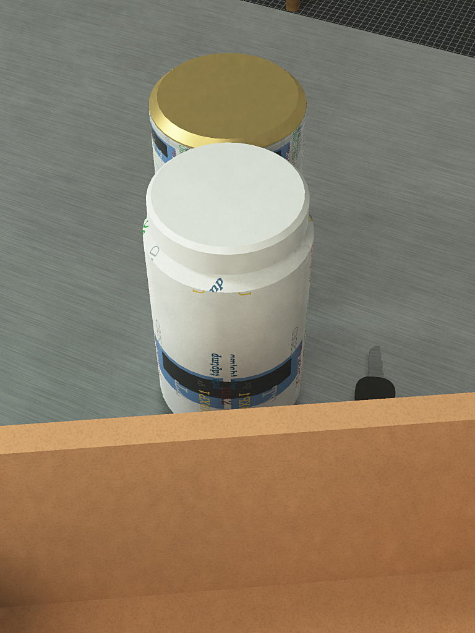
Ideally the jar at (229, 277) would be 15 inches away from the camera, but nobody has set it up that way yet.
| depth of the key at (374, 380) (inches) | 17.6 |
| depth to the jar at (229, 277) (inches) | 13.6 |
